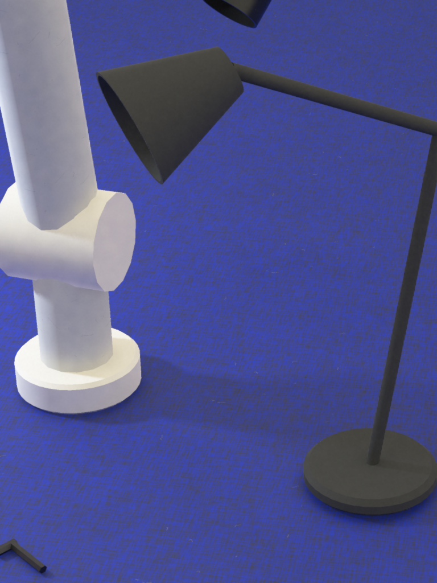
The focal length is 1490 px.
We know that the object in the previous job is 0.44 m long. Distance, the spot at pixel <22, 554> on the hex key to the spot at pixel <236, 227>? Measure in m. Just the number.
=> 0.67
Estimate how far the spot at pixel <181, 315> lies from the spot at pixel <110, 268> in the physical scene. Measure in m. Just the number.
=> 0.23
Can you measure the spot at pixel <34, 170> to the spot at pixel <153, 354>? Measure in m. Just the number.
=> 0.29
